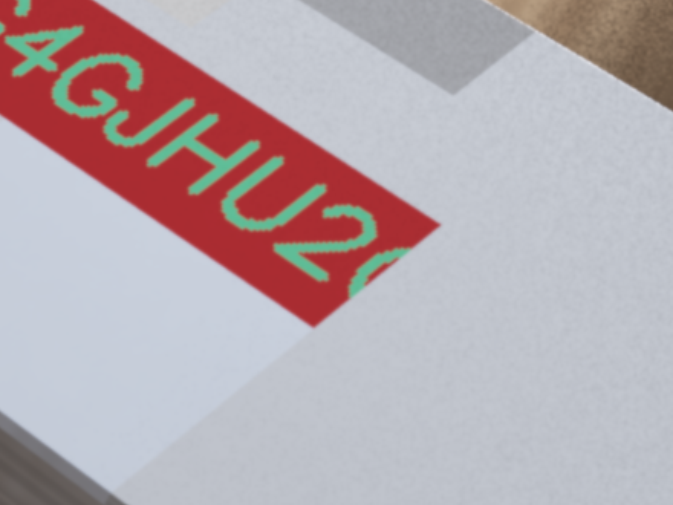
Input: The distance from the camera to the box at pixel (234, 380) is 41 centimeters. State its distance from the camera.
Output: 41 centimeters
